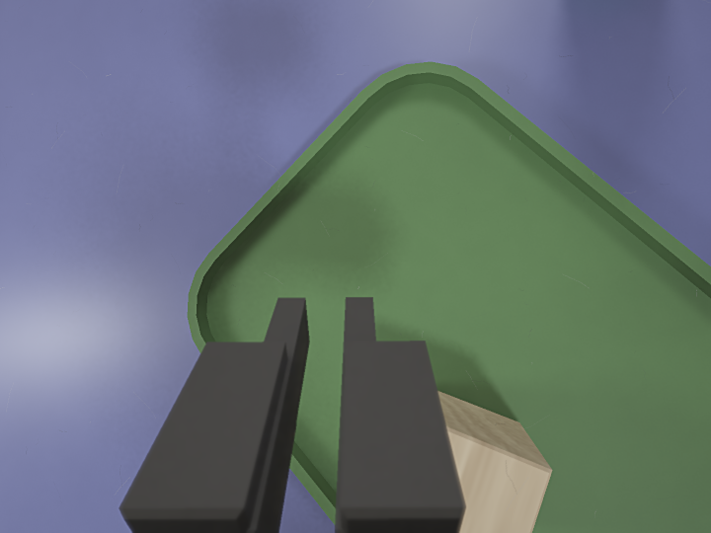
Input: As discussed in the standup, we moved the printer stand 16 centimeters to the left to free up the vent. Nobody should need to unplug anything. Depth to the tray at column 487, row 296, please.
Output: about 16.7 centimeters
